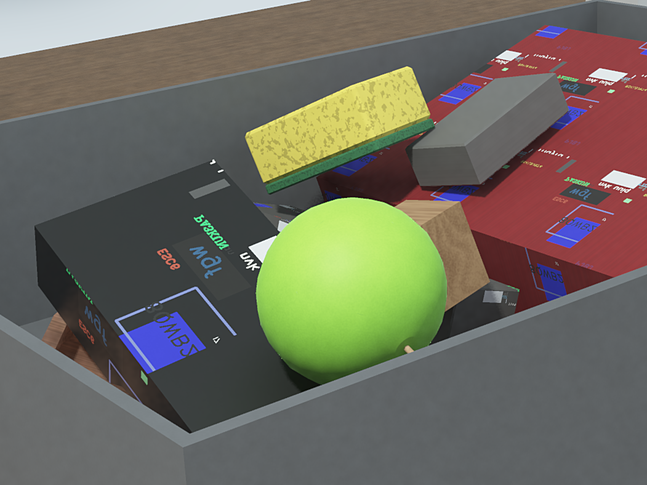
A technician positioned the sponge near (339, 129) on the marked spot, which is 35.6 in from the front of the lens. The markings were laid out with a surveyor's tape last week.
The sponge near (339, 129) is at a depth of 35.6 in.
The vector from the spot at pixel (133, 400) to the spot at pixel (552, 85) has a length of 20.1 in.
